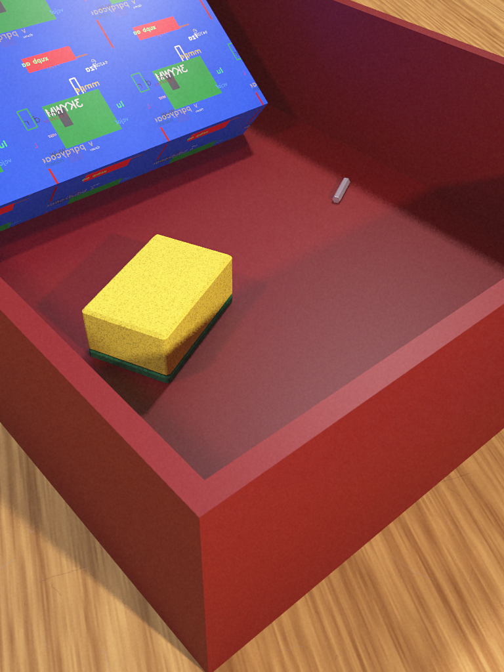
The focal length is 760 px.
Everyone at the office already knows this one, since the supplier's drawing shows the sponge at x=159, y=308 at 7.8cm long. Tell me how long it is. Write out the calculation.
Real size = 7.8 cm (your figure)
So the length is 7.8 cm.
